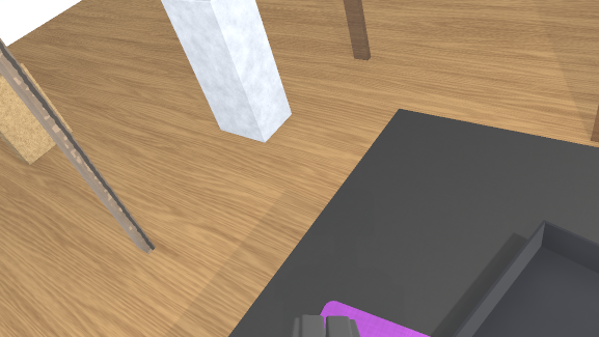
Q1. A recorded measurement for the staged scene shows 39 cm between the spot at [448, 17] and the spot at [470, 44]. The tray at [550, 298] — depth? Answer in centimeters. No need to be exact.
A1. 63

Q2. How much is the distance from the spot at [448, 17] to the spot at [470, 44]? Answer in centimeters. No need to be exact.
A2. 39

